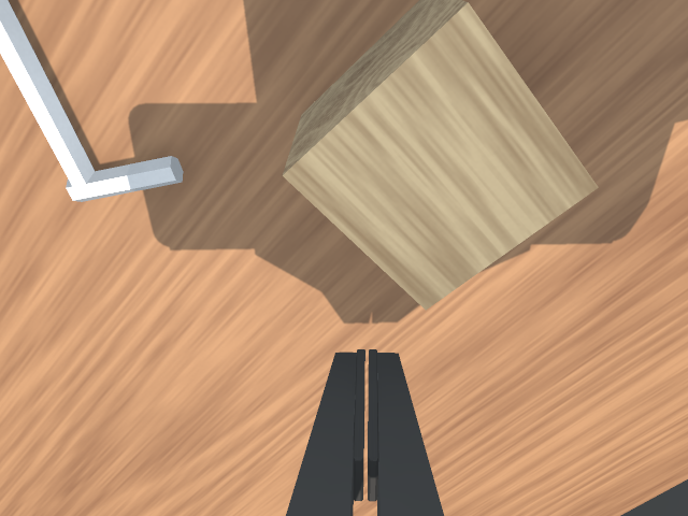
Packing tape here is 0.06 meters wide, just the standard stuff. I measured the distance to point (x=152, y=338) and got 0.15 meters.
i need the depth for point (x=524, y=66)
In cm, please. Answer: 10.9 centimetres.
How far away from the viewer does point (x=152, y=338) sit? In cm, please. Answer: 15 centimetres.
